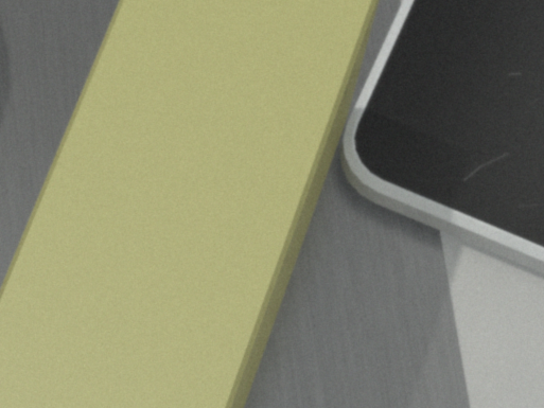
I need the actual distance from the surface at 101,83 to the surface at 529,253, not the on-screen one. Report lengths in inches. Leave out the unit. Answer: 3.9
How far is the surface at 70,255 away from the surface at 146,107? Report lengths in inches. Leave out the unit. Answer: 1.2
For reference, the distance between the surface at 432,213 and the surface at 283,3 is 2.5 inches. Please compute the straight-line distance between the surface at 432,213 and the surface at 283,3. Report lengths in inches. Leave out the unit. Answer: 2.5
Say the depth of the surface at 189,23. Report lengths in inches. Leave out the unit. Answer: 15.1
